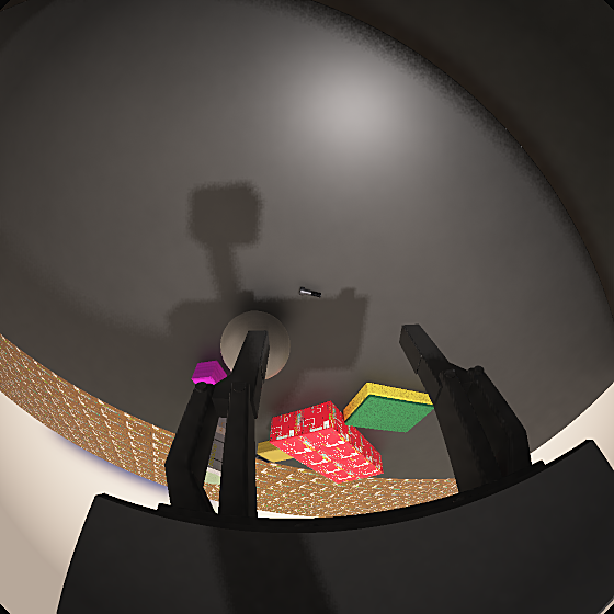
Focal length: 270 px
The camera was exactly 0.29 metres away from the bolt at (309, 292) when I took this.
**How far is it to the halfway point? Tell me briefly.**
It works out to 0.145 metres.

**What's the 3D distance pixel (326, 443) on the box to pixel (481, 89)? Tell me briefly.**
A straight line from pixel (326, 443) on the box to pixel (481, 89) would be 0.542 metres long.

